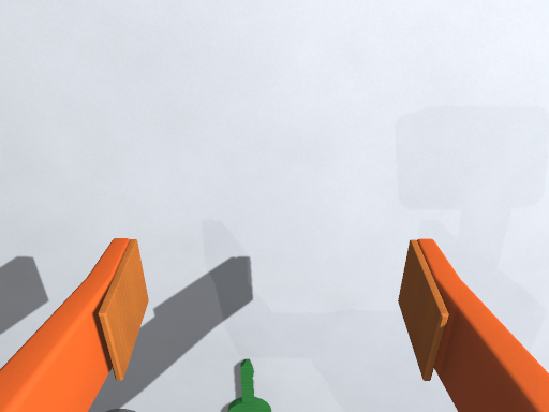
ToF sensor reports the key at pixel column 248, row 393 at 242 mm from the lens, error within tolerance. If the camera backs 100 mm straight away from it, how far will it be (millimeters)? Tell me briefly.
That would be 342 mm.

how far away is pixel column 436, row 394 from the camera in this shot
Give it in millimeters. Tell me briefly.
In camera coordinates, pixel column 436, row 394 has a depth of 245 mm.

